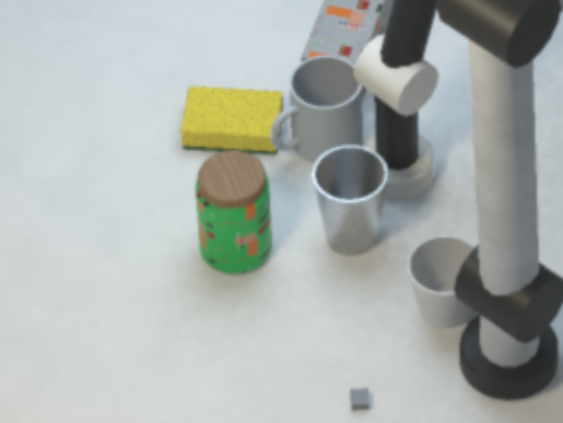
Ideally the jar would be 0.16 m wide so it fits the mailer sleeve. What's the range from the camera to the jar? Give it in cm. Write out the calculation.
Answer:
Real size ≈ 8.2 cm
Opposite edges: (196, 214), (268, 210)
Size in pixels = √((268 − 196)² + (214 − 210)²) = 72 px
Focal length ≈ 3660 px
Depth = focal length × real size ÷ size in pixels = 3660 × 8.2 ÷ 72 = 416.8 cm
